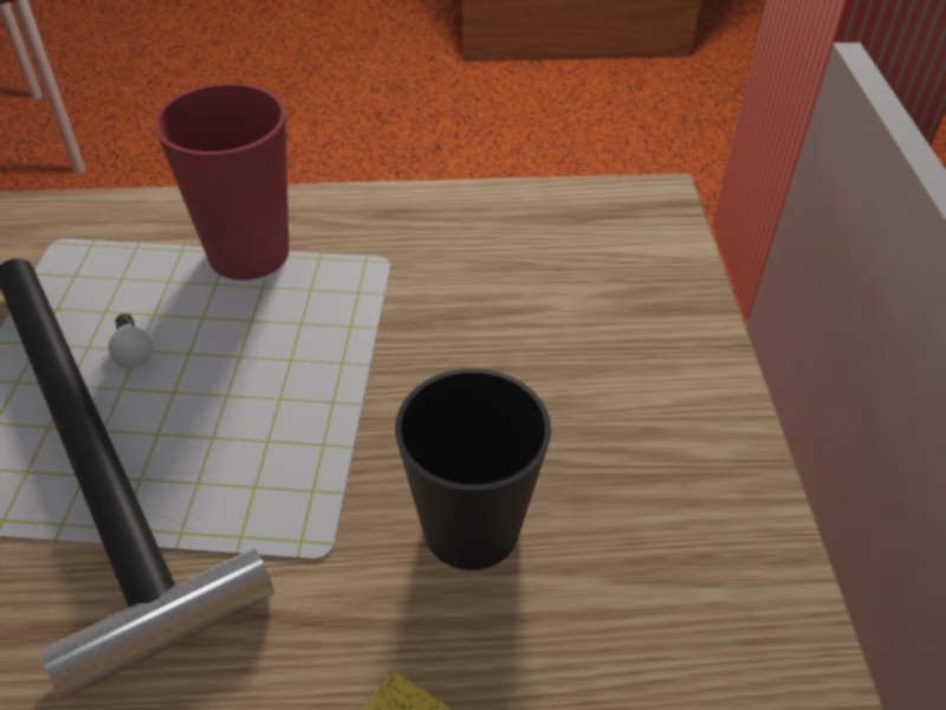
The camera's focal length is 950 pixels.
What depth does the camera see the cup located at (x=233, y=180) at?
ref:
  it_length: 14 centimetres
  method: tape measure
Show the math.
Physical size = 14.0 cm, as given
Edge pixels: (206, 85), (280, 267)
Apparent size = √((280 - 206)² + (267 - 85)²) = 196 px
Depth = focal length · physical size / apparent size = 950 · 14.0 / 196 = 67.9 cm
